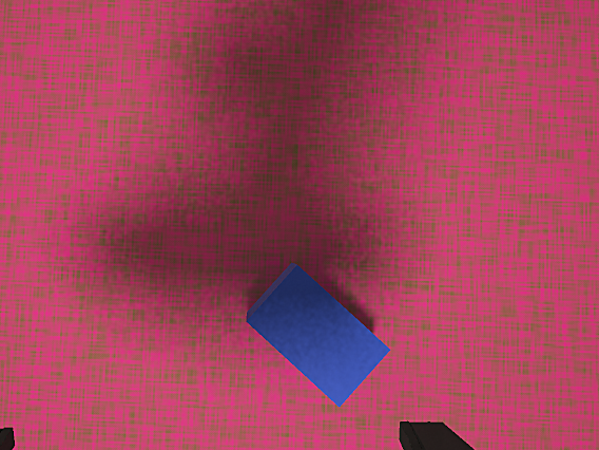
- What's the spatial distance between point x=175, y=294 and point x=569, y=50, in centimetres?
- I get 26.3 centimeters.
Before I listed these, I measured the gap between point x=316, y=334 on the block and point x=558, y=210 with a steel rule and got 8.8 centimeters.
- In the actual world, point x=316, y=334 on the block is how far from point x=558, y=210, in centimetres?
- Based on your figure, 8.8 centimeters.
